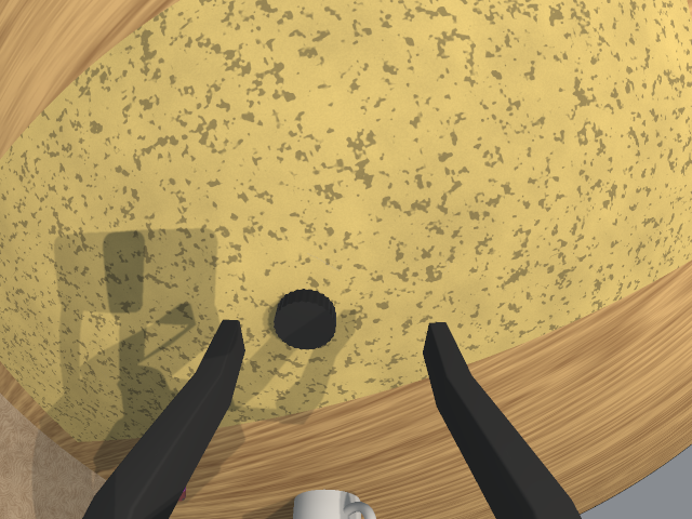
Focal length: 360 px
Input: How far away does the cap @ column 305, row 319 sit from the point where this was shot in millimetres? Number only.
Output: 174
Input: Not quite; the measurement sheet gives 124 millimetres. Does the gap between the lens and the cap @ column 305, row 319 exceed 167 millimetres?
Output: no
